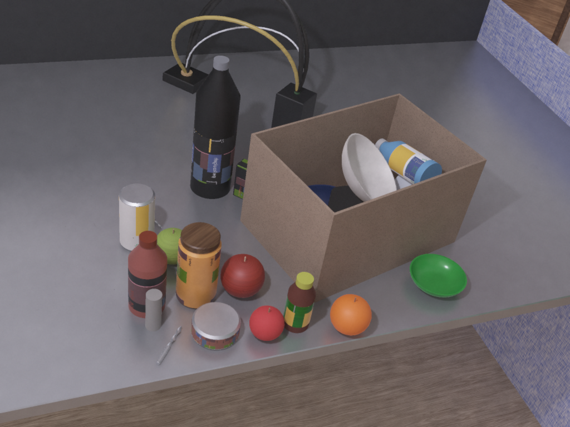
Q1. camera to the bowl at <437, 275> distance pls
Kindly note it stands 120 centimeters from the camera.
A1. 120 centimeters

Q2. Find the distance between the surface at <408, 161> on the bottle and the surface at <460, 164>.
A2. 9 centimeters

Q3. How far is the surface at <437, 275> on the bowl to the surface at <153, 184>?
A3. 52 centimeters

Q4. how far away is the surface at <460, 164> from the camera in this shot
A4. 121 centimeters

